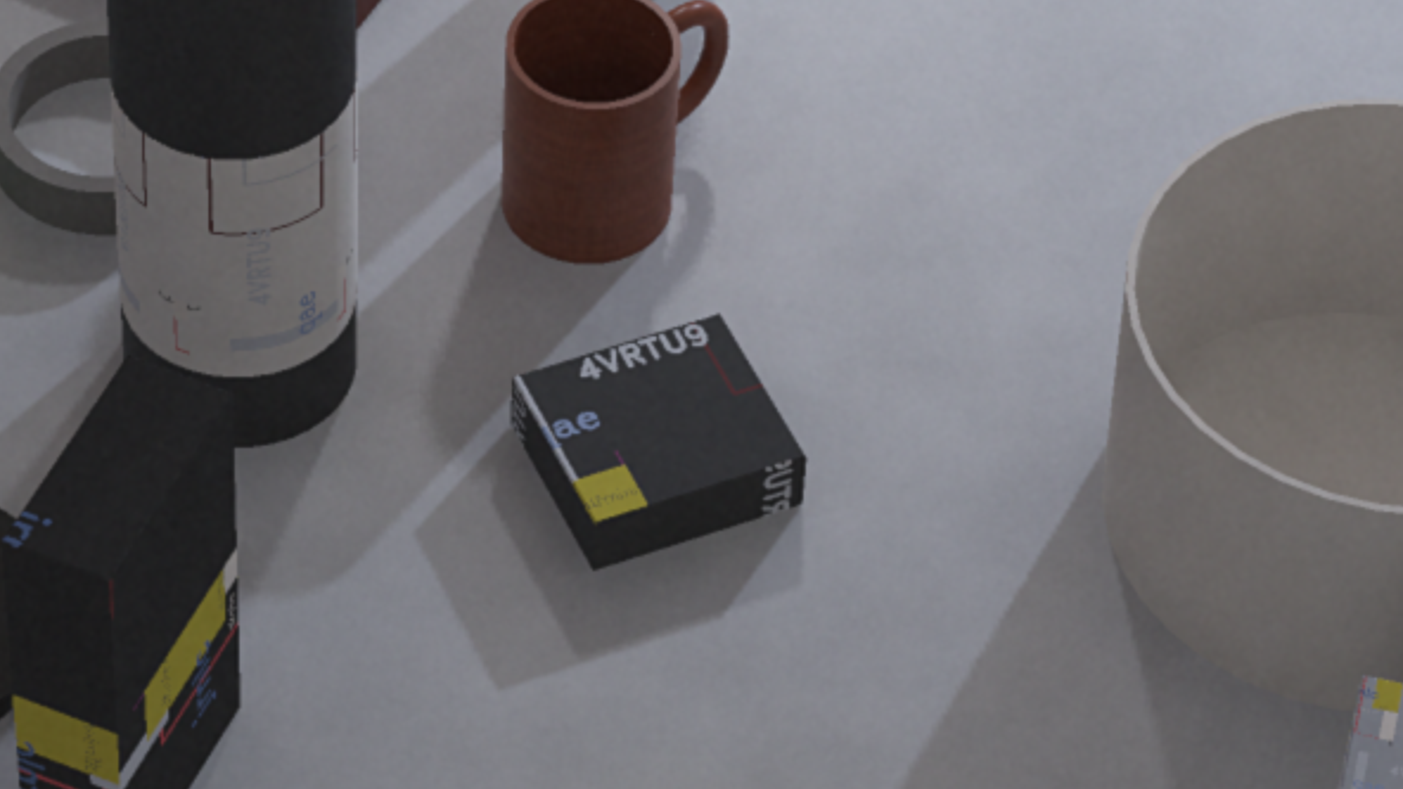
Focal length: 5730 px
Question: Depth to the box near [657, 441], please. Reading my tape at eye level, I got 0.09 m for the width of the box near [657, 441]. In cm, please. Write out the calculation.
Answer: Actual span: about 9.0 cm (as stated)
Opposite edges: (540, 478), (773, 403)
Apparent span = sqrt((773 - 540)^2 + (478 - 403)^2) = 245 px
Distance from the camera = focal length * actual span / apparent span = 5730 * 9.0 / 245 = 210.5 cm
